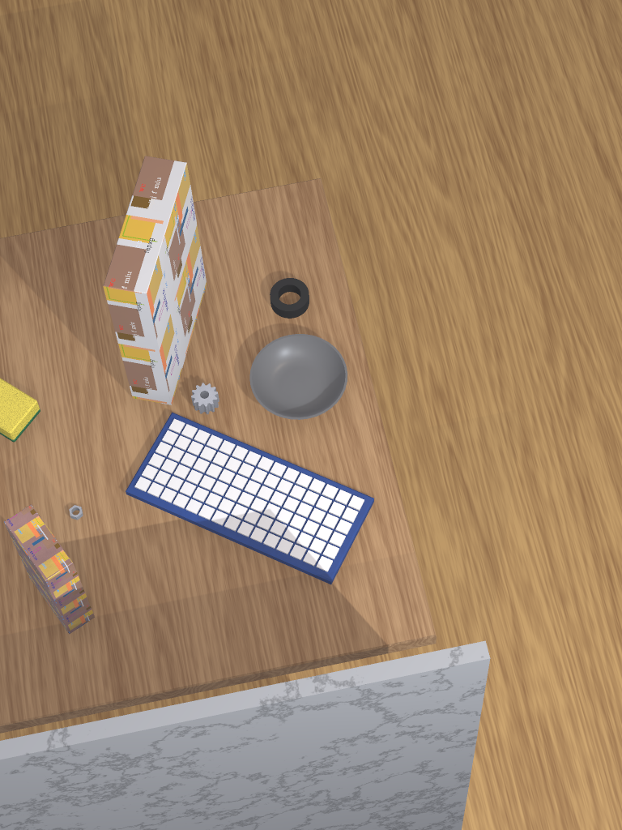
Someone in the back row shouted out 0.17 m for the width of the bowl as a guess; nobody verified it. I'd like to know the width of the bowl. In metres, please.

My estimate is 0.13 m.

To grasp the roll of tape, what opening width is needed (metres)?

Just about 0.05 m.

